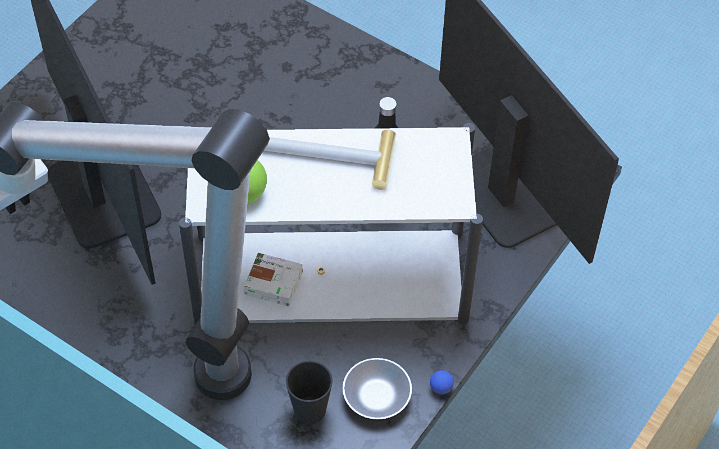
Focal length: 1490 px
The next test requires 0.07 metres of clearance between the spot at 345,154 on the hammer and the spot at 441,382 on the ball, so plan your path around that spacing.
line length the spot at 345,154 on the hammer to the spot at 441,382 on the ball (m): 0.45
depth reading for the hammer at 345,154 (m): 2.55
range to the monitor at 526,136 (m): 2.75
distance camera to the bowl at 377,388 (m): 2.69
